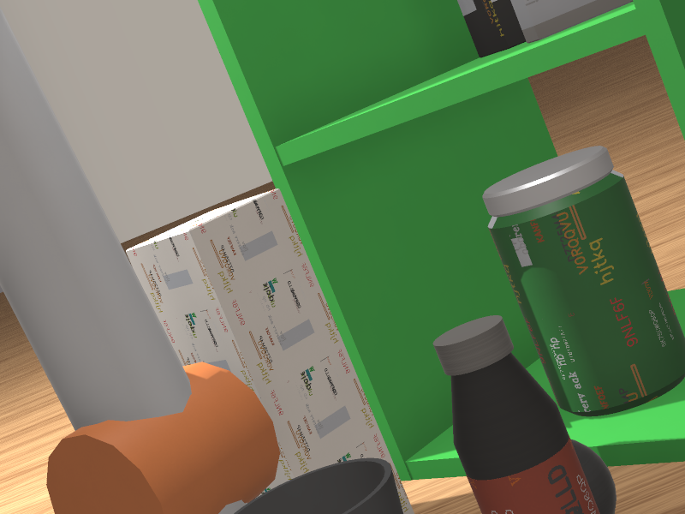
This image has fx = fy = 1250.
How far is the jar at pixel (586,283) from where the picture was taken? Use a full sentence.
The jar at pixel (586,283) is at a depth of 28 inches.
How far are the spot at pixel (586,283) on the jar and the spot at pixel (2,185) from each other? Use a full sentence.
The vector from the spot at pixel (586,283) on the jar to the spot at pixel (2,185) has a length of 13 inches.
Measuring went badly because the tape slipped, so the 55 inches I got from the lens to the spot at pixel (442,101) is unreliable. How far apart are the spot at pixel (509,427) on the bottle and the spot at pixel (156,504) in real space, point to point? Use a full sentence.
As the crow flies, the spot at pixel (509,427) on the bottle to the spot at pixel (156,504) is 8 inches.
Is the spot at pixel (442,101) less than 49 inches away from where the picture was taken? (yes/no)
Yes
